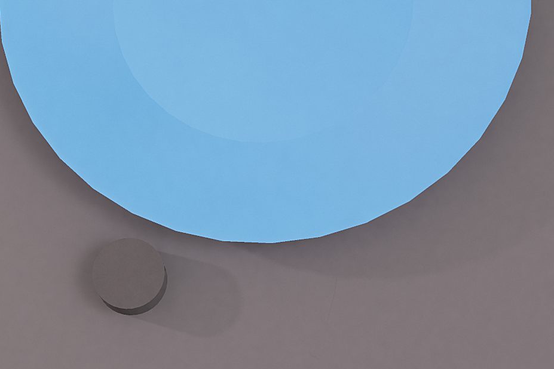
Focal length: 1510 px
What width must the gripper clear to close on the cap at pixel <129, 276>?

3.4 centimeters

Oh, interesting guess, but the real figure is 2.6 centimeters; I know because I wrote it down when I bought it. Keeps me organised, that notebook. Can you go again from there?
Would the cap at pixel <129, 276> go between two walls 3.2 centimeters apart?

yes

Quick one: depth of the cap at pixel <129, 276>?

54.7 centimeters

